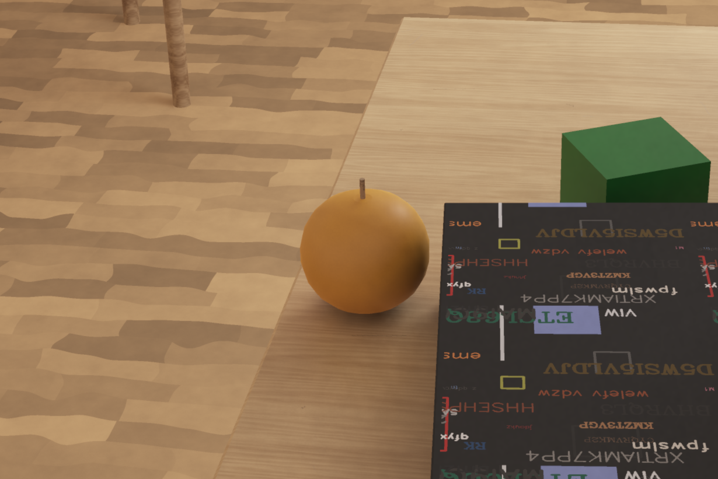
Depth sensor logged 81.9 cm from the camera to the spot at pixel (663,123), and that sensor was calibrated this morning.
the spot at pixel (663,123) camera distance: 81.9 cm
